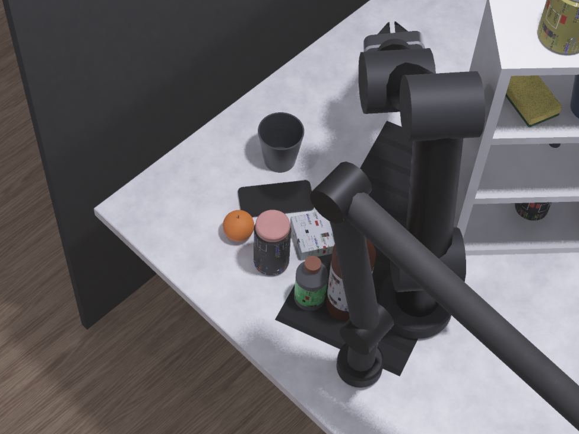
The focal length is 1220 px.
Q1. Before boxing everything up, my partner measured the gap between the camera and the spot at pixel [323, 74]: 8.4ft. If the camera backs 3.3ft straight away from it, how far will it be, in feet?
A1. 11.7ft

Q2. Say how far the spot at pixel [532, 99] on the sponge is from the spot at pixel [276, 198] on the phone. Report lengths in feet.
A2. approximately 1.9ft

